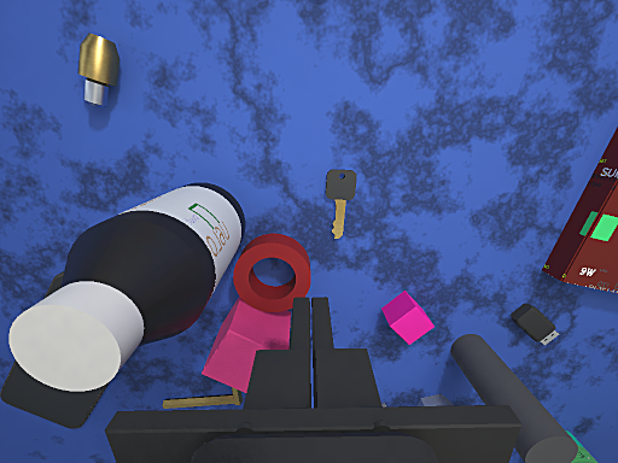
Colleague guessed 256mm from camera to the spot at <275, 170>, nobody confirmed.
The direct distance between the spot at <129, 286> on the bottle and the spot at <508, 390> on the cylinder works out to 225mm.
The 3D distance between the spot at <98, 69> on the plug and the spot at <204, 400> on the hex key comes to 249mm.
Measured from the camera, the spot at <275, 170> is 191mm away.
